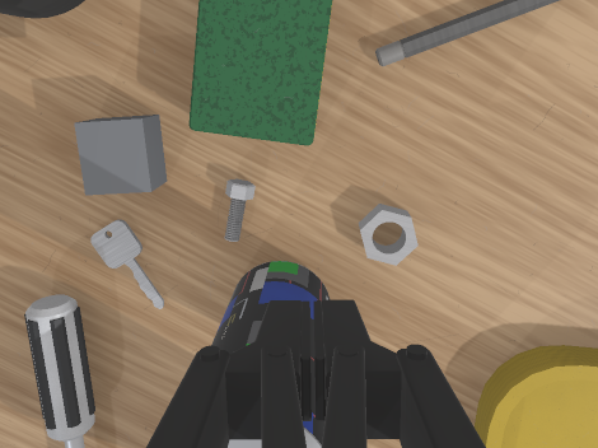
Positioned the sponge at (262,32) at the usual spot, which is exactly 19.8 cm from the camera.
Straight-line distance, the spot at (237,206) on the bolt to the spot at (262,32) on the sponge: 7.5 cm.
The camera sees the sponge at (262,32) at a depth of 19.8 cm.
